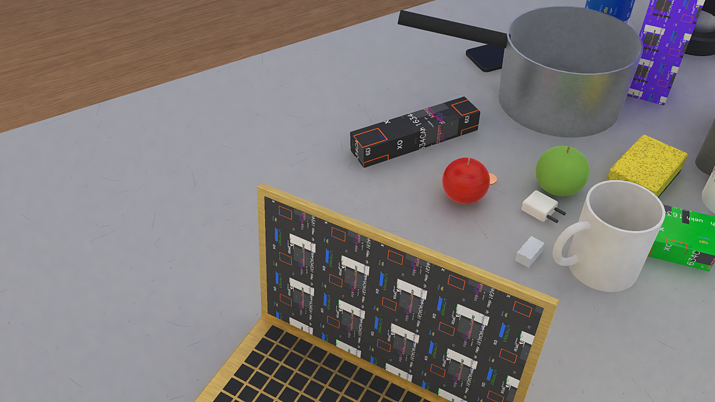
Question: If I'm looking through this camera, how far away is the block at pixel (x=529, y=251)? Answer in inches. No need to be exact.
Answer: 32 in

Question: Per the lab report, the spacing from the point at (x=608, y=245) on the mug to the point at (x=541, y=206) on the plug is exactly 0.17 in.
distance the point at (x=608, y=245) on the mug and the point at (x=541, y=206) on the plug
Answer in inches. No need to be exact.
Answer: I think there's been a mix-up: it looks like 6 in, not 0.17 in.

